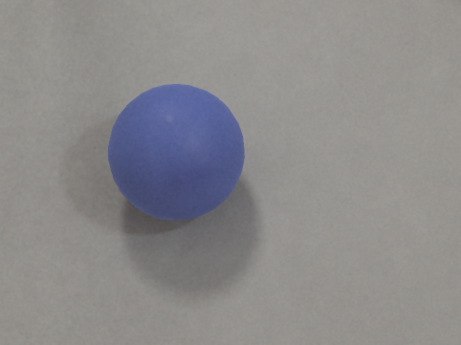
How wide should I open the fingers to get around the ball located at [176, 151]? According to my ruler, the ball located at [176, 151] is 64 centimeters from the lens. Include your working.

Depth = 64.0 cm (from the question)
Endpoints: (108, 152), (244, 152)
Span in pixels = 244 − 108 = 136 px
Focal length ≈ 1350 px
Actual span = depth × span in pixels / focal length = 64.0 × 136 / 1350 = 6.4 cm
